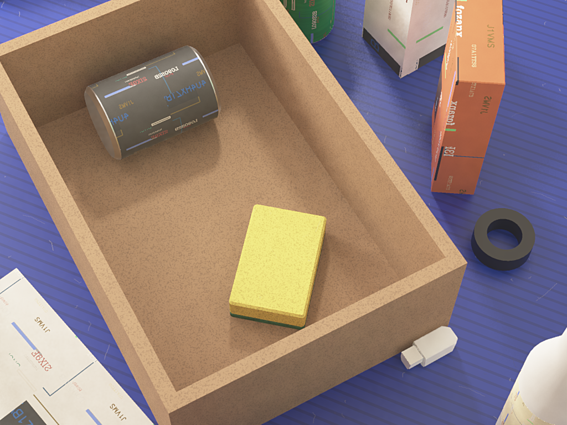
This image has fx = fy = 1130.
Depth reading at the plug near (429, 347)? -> roughly 963mm
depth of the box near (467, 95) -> roughly 934mm
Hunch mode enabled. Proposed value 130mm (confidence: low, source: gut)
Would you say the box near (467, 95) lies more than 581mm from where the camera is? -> yes
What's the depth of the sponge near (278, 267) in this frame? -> roughly 988mm
